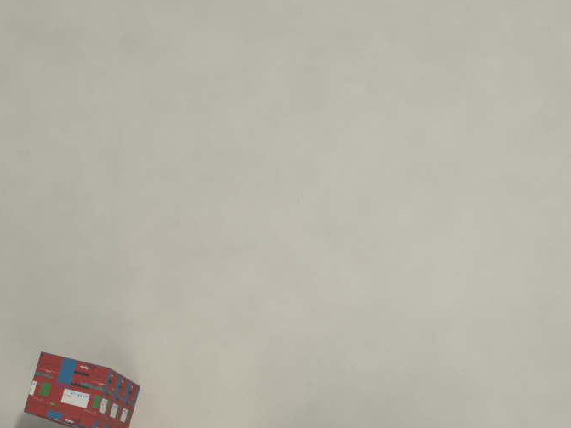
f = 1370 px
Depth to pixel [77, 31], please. 1.8 meters
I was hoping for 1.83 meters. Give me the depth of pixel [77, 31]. 1.8 meters
